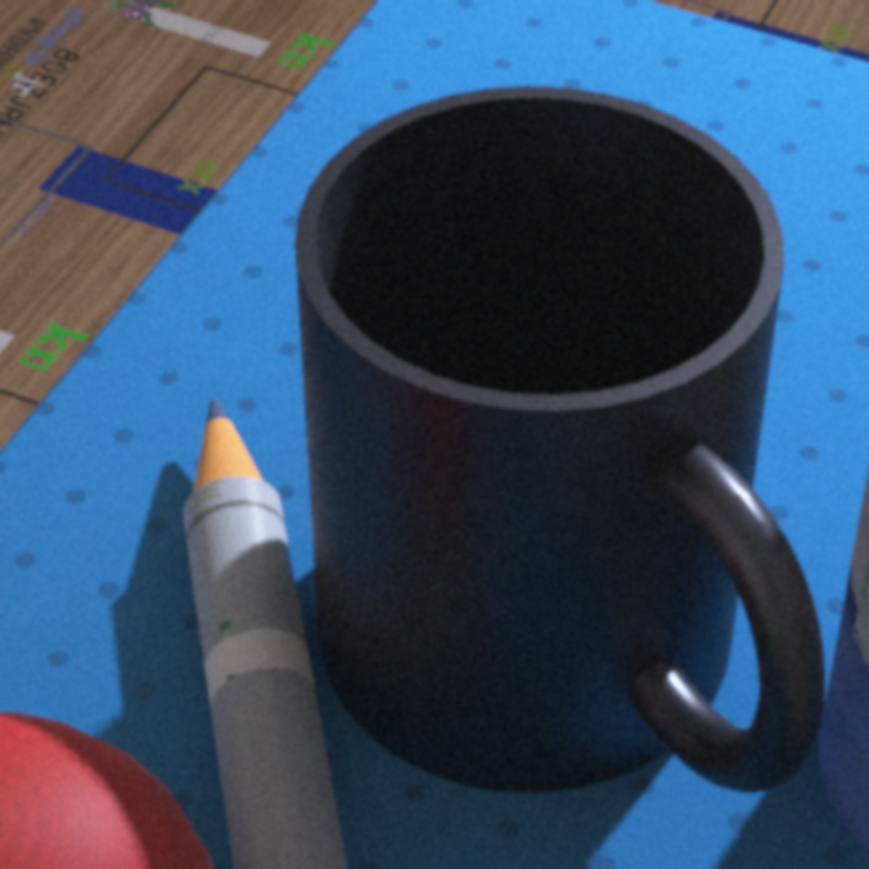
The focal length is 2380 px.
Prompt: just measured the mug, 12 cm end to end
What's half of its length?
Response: 6 cm

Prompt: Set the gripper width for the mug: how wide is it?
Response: 7.4 cm

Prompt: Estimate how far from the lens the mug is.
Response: 36.2 cm

